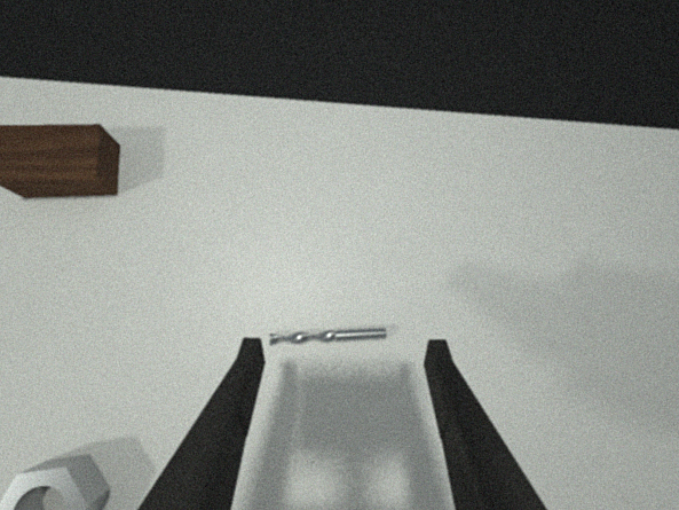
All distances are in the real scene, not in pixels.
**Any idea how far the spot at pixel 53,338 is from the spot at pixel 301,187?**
I get 176 mm.

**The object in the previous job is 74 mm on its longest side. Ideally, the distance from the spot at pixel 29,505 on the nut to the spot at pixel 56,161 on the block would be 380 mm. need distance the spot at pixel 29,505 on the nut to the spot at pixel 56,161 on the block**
They're about 186 mm apart.

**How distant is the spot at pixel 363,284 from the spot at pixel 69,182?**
It's about 187 mm.

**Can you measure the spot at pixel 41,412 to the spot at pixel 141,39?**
Roughly 1328 mm.

